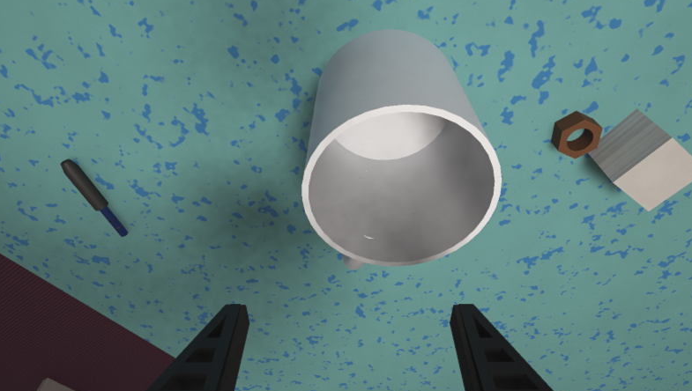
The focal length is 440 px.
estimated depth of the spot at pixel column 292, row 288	394 mm
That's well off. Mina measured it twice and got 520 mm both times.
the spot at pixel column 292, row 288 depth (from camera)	520 mm
